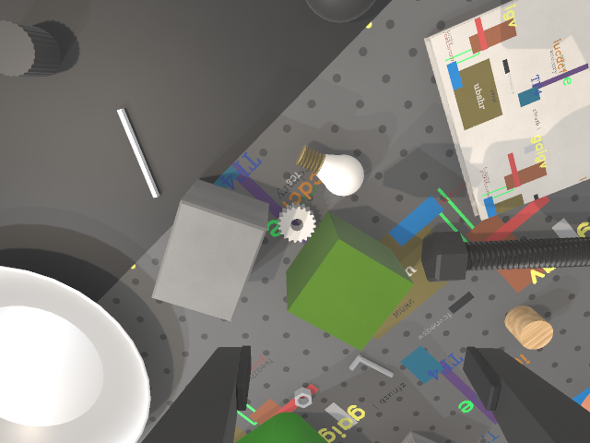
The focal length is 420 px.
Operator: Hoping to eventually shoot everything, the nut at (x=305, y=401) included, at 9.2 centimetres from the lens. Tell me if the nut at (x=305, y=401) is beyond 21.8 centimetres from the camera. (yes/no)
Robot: yes
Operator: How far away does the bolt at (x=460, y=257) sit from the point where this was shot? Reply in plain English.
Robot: The camera depth at the bolt at (x=460, y=257) is 26 centimetres.
